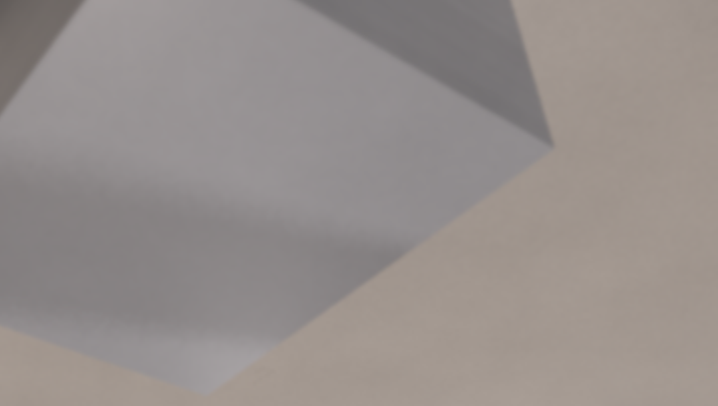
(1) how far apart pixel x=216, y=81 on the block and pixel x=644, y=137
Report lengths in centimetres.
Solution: about 7.7 cm
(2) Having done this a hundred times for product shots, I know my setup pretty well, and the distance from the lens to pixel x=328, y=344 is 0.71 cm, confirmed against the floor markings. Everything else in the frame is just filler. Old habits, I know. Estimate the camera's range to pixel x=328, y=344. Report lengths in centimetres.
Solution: I think there's been a mix-up: it looks like 16.9 cm, not 0.71 cm.
